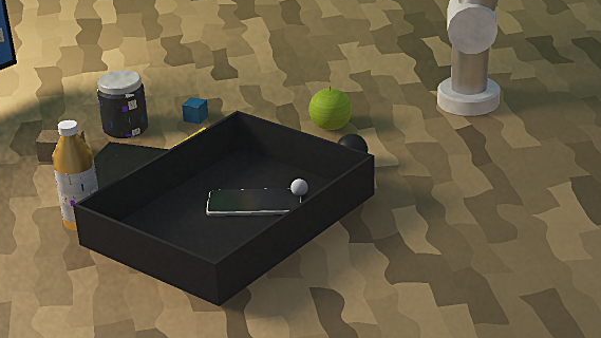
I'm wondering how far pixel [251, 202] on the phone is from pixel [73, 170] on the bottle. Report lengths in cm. 30
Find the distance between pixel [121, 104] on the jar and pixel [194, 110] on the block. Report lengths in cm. 14
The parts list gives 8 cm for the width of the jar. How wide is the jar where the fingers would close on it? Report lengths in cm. 8
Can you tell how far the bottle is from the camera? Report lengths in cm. 186
